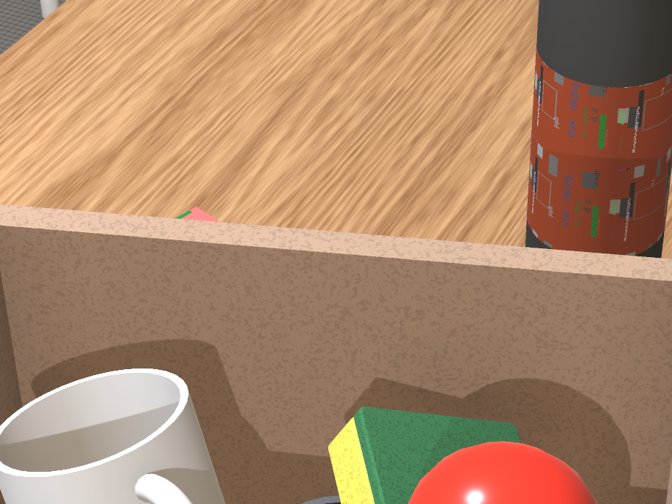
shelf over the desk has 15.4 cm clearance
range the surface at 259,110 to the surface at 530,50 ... 19.1 cm
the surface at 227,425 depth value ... 78.5 cm
